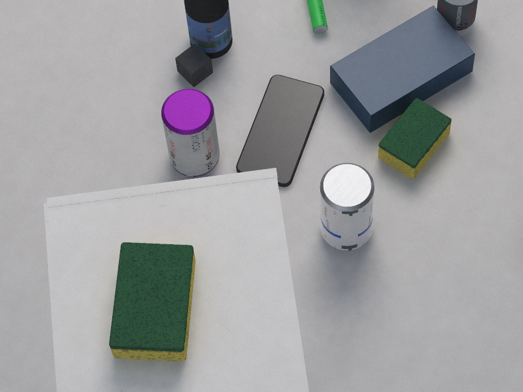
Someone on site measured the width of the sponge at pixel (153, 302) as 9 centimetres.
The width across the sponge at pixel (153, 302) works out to 9 centimetres.
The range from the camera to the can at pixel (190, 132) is 255 centimetres.
